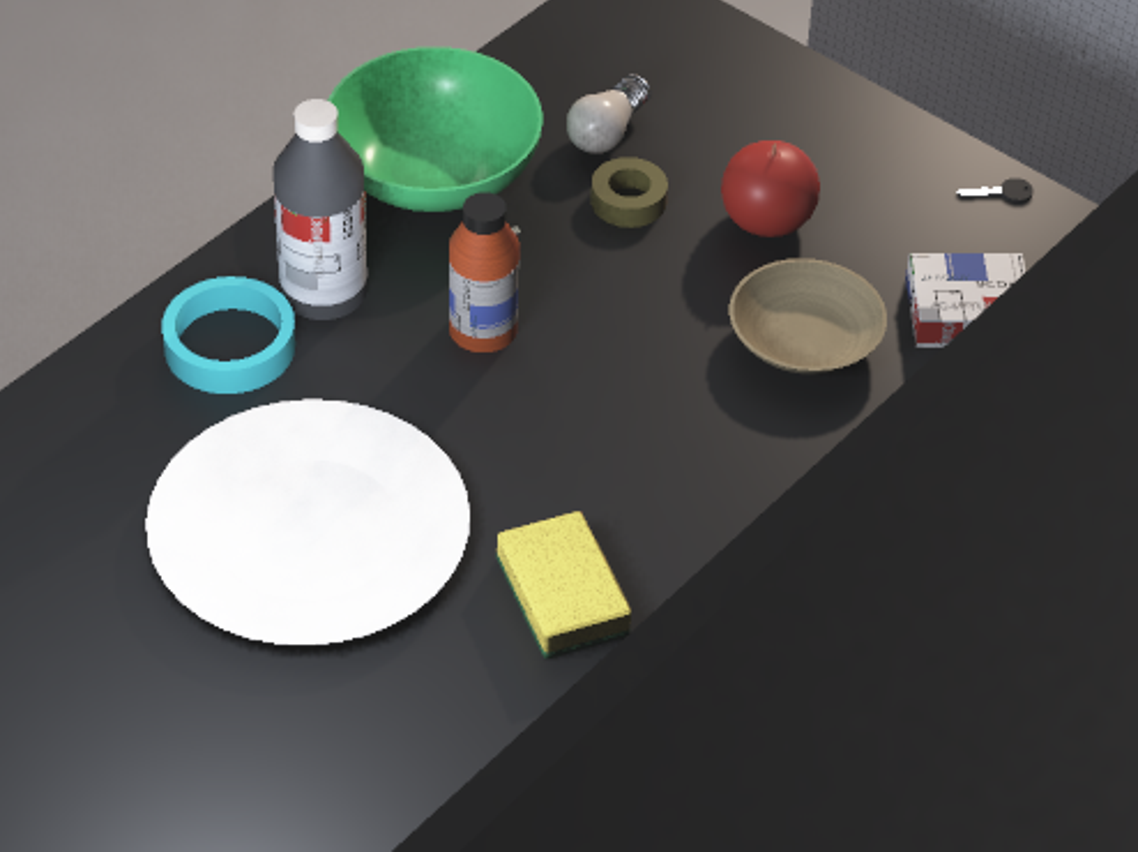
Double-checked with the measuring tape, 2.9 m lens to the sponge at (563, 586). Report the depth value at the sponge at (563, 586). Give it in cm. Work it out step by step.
Distance = 290.0 cm (as stated)
No estimate is needed, so the answer is 290.0 cm.
